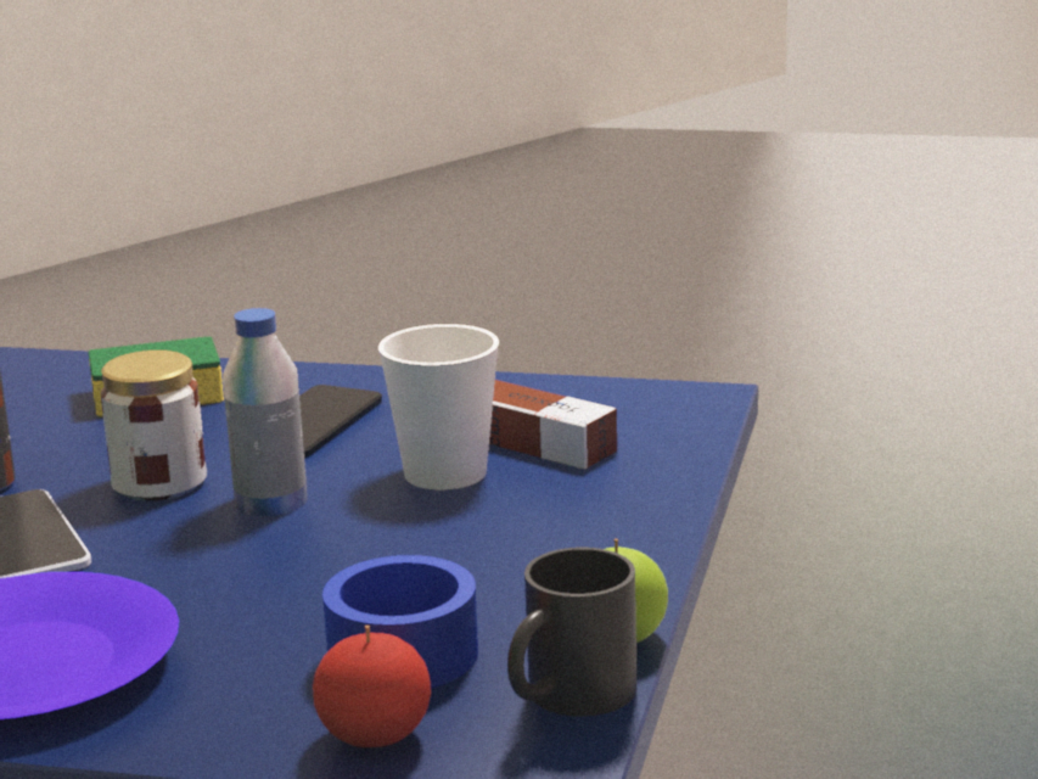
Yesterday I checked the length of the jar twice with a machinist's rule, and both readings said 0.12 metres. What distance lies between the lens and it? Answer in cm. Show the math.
True span = 12.0 cm (your figure)
Opposite edges: (145, 351), (160, 500)
Apparent span = √((160 - 145)² + (500 - 351)²) = 150 px
Focal length ≈ 1920 px
Distance = focal length · true span / apparent span = 1920 · 12.0 / 150 = 153.6 cm
